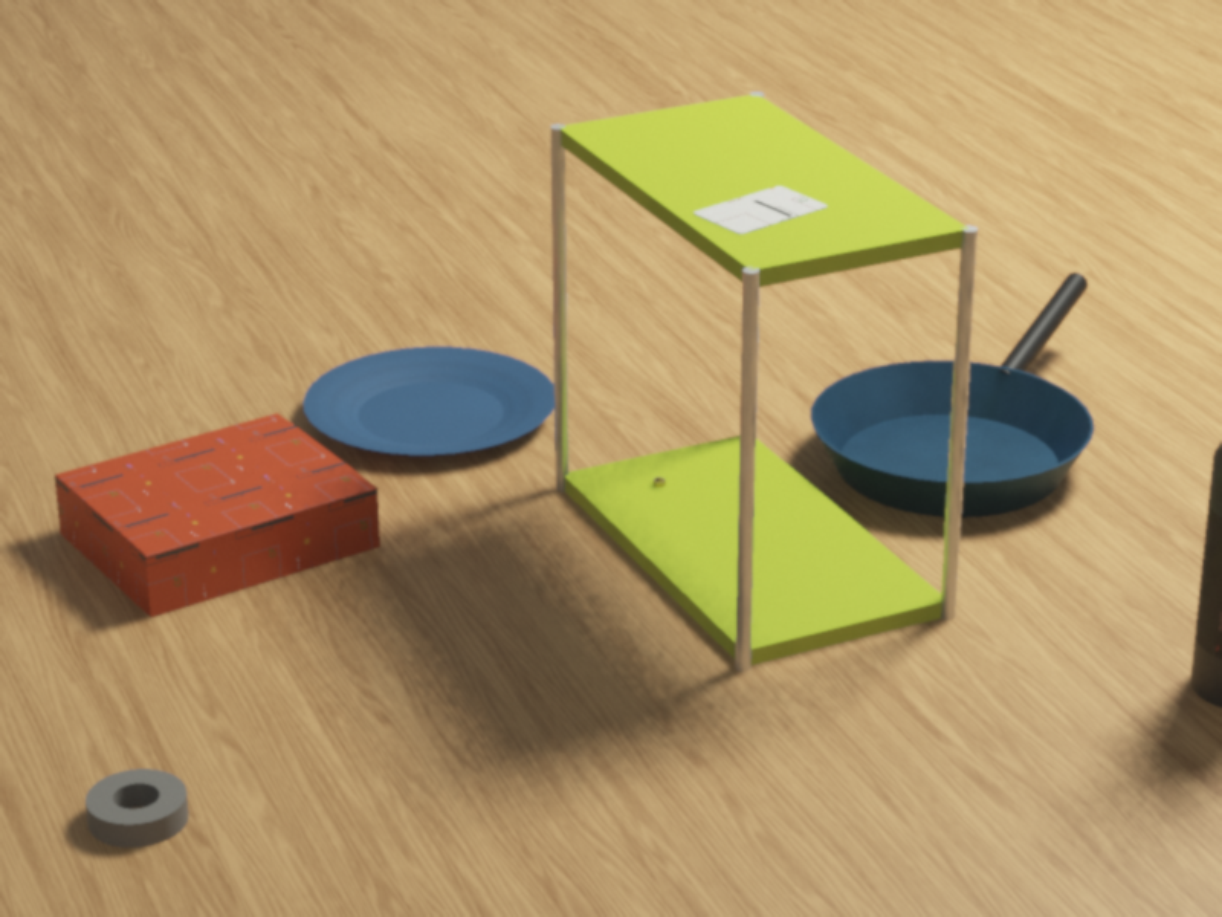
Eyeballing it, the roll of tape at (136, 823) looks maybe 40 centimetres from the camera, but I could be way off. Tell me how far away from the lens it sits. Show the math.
Actual span ~ 6.6 cm
Edge pixels: (87, 812), (186, 804)
Span in pixels = sqrt((186 - 87)**2 + (812 - 804)**2) = 99 px
Focal length ~ 2840 px
Depth = focal length * actual span / span in pixels = 2840 * 6.6 / 99 = 189.3 cm
